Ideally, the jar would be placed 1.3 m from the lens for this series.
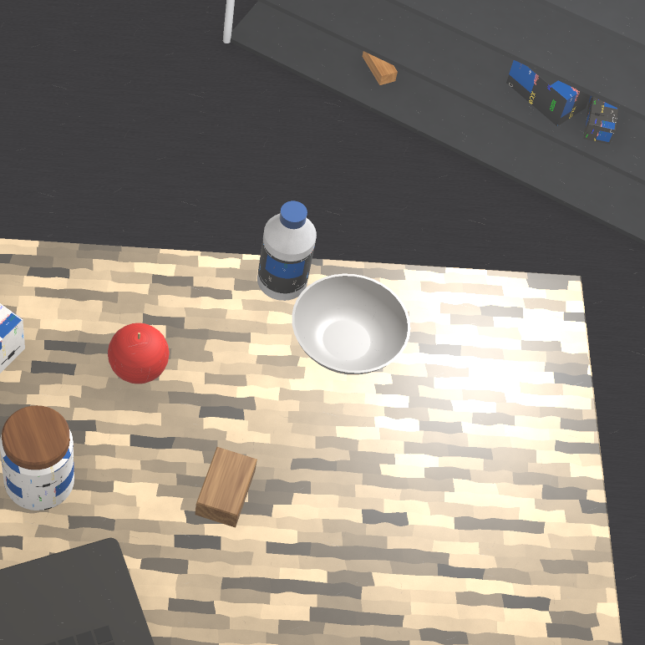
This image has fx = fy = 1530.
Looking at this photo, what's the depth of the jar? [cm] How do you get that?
Physical size ≈ 7.5 cm
Edge pixels: (1, 459), (73, 456)
Size in pixels = √((73 − 1)² + (459 − 456)²) = 72 px
Depth = focal length × physical size ÷ size in pixels = 1530 × 7.5 ÷ 72 = 159.4 cm
